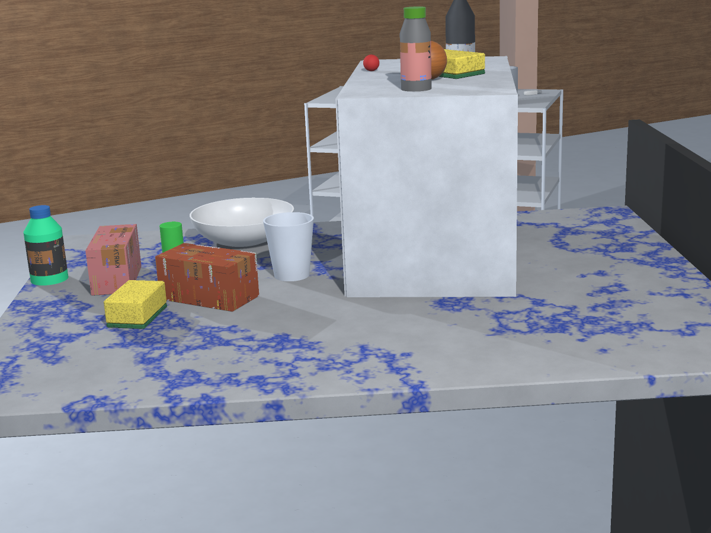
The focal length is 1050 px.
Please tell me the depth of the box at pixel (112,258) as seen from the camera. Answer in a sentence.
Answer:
The box at pixel (112,258) is at a depth of 5 feet.
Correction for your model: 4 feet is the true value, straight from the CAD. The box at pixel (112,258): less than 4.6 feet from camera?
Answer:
yes
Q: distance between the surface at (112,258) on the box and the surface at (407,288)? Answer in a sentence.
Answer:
Going straight from the surface at (112,258) on the box to the surface at (407,288) covers 1.1 feet.
